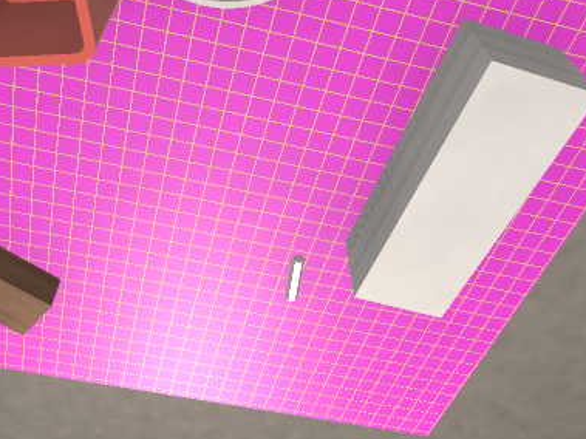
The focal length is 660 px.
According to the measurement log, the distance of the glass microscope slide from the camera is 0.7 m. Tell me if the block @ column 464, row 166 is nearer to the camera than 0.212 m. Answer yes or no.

no

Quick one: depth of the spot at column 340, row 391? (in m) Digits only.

0.502

